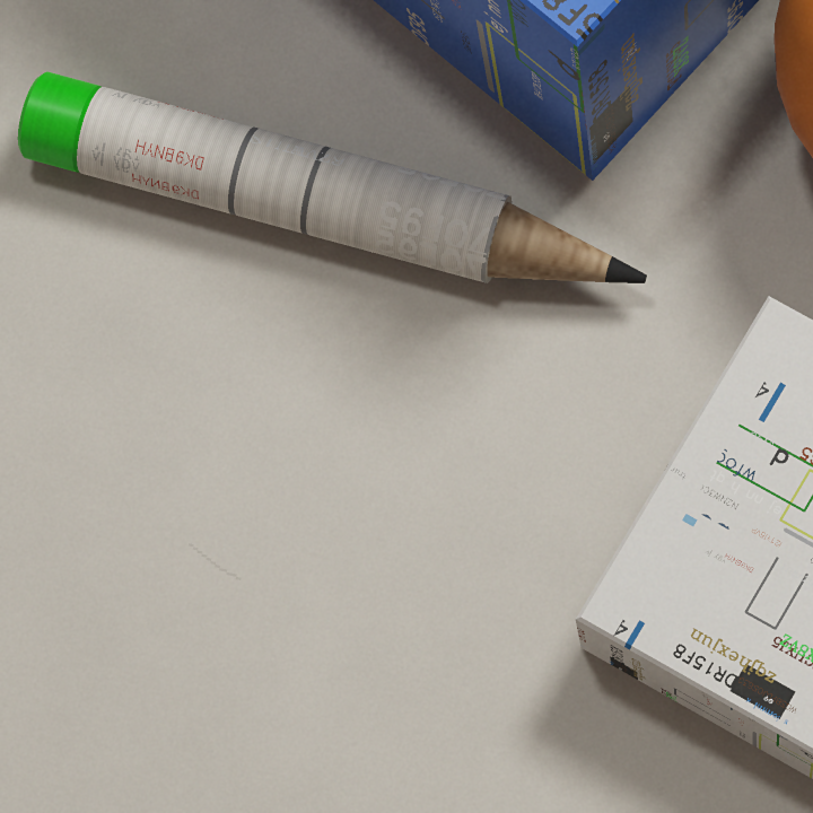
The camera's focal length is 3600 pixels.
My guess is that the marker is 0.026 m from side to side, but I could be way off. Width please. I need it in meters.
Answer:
0.018 m
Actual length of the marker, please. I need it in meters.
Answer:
0.134 m
